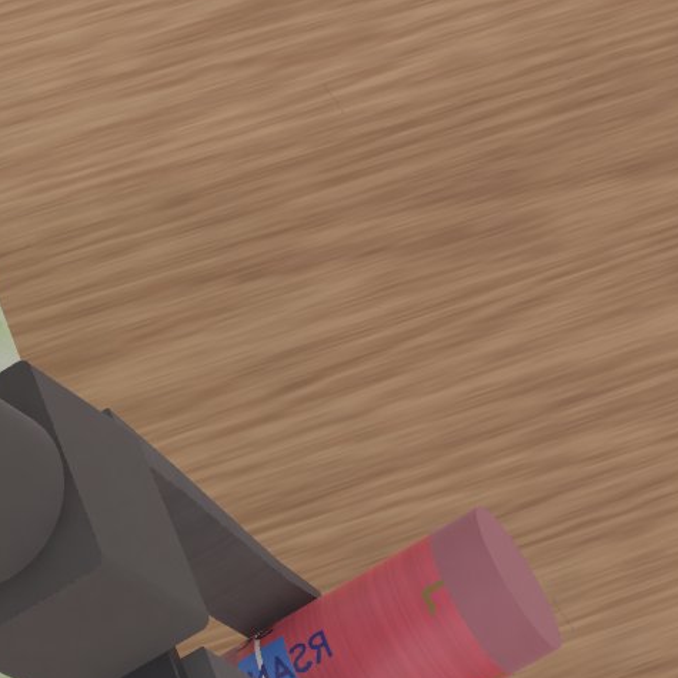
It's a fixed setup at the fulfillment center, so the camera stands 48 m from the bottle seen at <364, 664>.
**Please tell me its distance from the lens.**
About 0.701 m, going by the photo. Is 48 m a typo?

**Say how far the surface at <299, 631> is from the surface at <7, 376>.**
0.16 m

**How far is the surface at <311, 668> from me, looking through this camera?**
0.705 m

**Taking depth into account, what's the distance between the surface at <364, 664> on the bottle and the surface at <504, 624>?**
0.04 m

